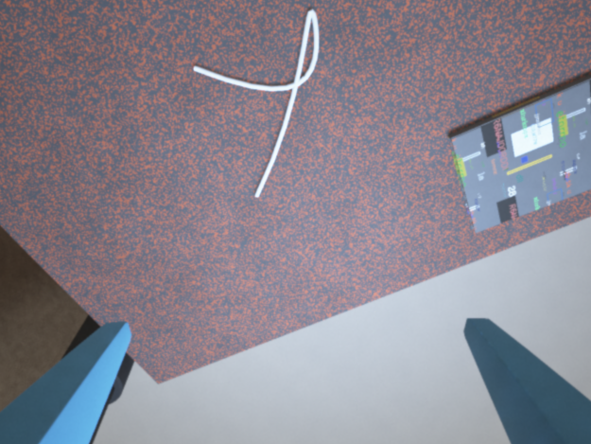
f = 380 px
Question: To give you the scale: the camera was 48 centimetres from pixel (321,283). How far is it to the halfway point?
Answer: Going by the figure you gave, it's 24 centimetres.

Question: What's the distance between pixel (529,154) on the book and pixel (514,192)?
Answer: It comes to 4.3 centimetres.

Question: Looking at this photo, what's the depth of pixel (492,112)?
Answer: That's 38.7 centimetres.

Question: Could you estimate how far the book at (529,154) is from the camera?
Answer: Depth: 40 centimetres.

